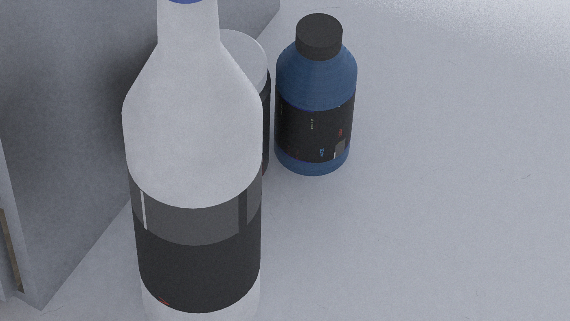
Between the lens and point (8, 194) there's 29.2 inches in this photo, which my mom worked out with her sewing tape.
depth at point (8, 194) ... 29.2 inches
